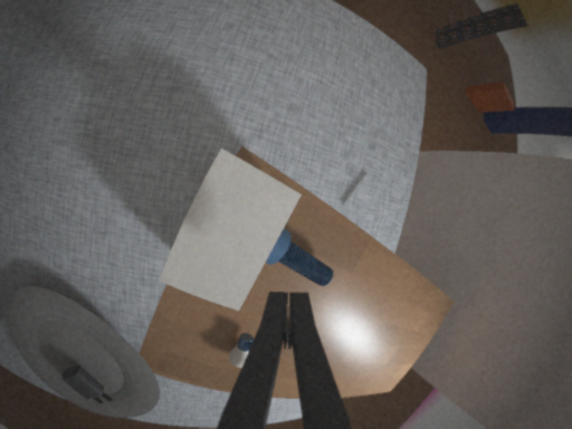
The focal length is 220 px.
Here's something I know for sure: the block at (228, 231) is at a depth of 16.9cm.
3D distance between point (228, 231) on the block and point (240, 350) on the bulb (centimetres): 18.8
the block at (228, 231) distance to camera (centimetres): 16.9
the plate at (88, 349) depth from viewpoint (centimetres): 19.1
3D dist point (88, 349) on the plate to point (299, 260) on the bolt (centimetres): 34.1
